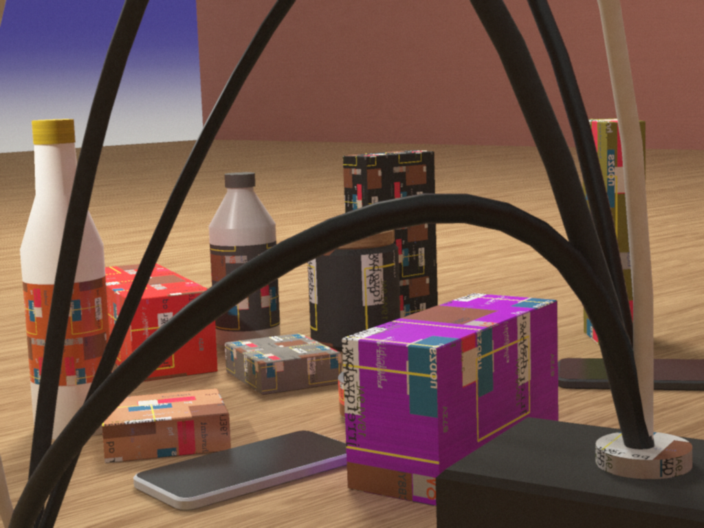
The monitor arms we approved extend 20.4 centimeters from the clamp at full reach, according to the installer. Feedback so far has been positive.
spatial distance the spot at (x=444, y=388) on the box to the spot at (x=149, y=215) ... 178.6 centimeters
